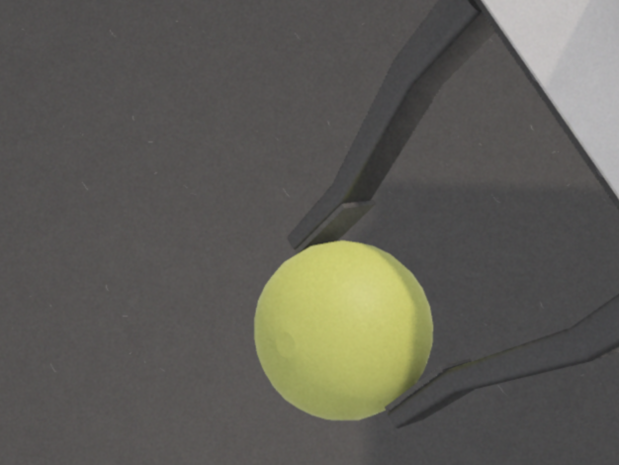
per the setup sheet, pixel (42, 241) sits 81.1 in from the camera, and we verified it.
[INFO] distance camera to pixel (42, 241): 81.1 in
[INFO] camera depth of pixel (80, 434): 72.8 in
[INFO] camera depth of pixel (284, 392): 18.8 in
